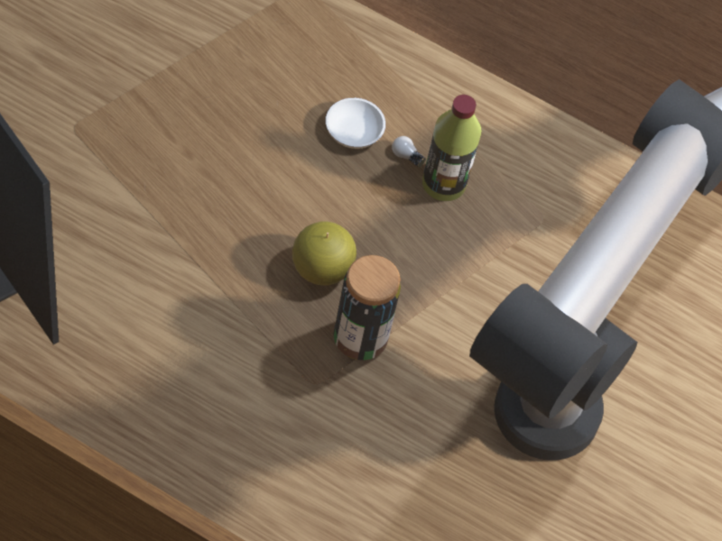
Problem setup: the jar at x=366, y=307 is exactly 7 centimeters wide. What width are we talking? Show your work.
True size = 7.0 cm (as stated)
No estimate is needed, so the answer is 7.0 cm.
